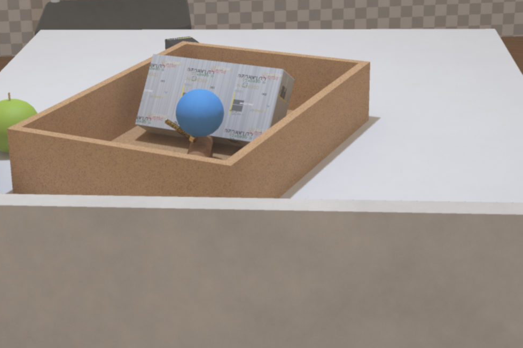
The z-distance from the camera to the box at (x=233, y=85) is 1253 mm.
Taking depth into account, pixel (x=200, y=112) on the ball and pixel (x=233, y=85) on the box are 91 mm apart.
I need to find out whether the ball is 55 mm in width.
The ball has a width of 52 mm.
